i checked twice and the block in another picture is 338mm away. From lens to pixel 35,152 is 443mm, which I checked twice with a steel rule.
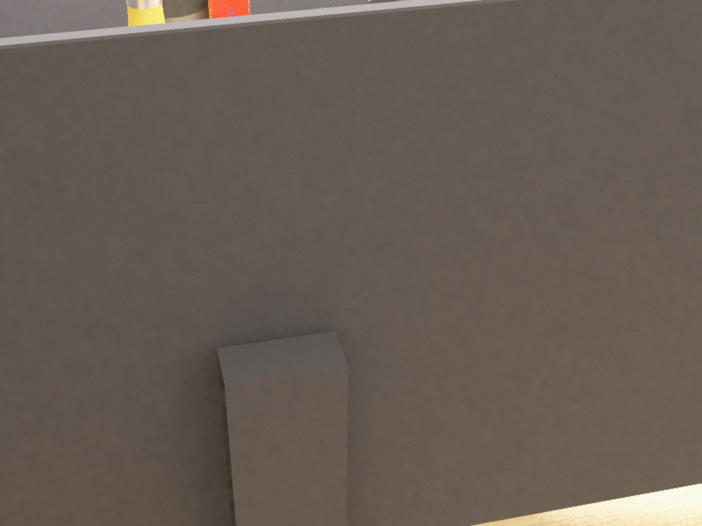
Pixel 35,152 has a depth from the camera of 443mm.
